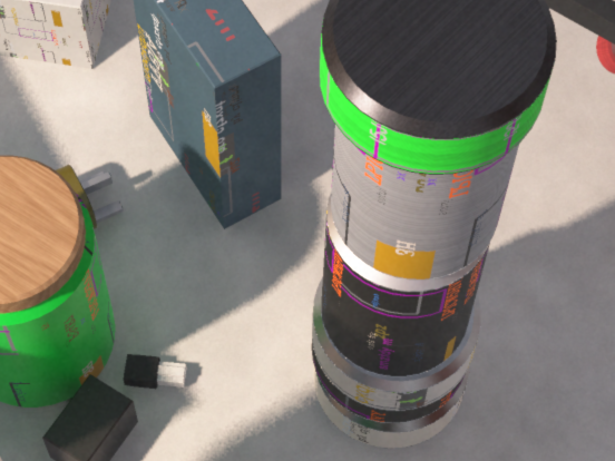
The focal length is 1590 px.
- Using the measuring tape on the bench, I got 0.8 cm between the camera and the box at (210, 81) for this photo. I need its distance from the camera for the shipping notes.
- 0.8 cm can't be right. It looks like about 0.801 meters.
